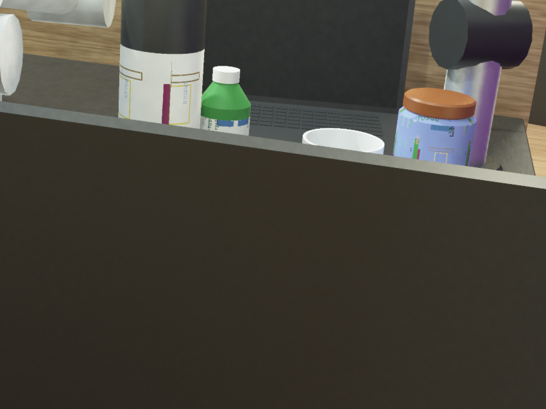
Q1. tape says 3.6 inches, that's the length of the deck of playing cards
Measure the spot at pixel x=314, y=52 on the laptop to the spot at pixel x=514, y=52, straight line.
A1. approx. 15.3 inches

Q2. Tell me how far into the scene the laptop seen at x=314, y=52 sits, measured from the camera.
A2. approx. 52.9 inches

